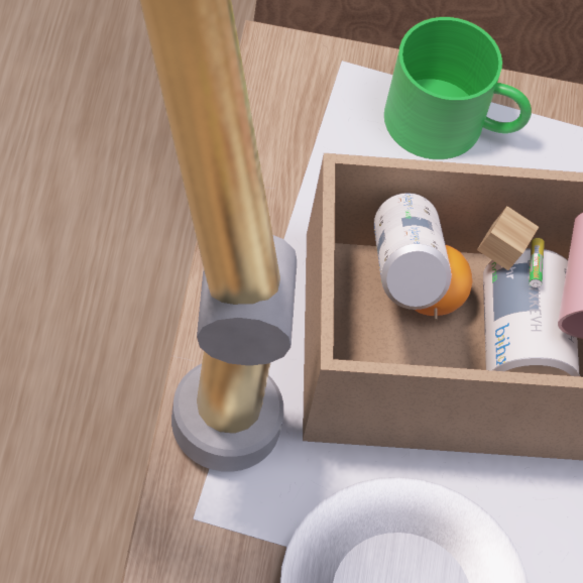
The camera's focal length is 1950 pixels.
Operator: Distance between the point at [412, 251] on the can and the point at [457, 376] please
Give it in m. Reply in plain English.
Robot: About 0.1 m, straight-line.
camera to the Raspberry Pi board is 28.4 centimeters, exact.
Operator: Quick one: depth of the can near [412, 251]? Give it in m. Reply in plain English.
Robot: The depth is 1.48 m.
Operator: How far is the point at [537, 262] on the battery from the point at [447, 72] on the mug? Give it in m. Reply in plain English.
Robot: About 0.26 m.
